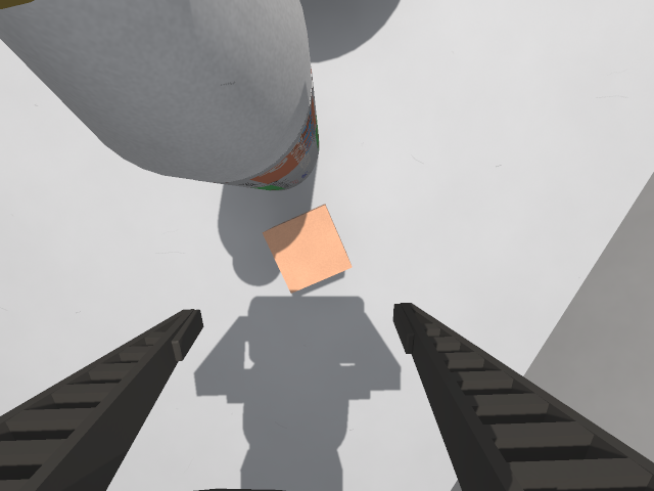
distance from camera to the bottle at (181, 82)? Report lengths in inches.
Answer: 1.7
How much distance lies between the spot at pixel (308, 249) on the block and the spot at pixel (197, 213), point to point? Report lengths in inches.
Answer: 3.3
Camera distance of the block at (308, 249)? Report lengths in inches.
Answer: 6.2
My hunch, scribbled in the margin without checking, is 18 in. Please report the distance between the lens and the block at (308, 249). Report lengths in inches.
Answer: 6.2
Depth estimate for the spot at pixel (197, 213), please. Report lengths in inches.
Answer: 7.5
